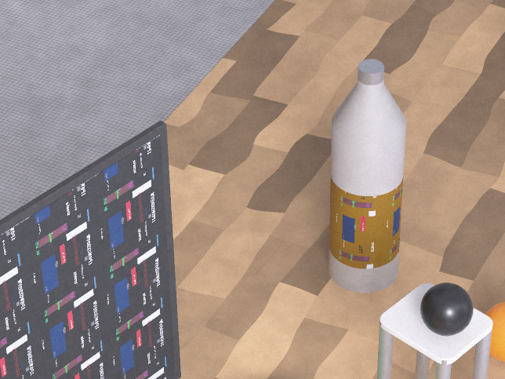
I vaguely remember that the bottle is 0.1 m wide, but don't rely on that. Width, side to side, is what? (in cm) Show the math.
Depth ≈ 200.8 cm
Opposite edges: (331, 174), (402, 176)
Size in the image = √((402 - 331)² + (176 - 174)²) = 71 px
Focal length ≈ 1680 px
True size = depth × size in the image / focal length = 200.8 × 71 / 1680 = 8.5 cm
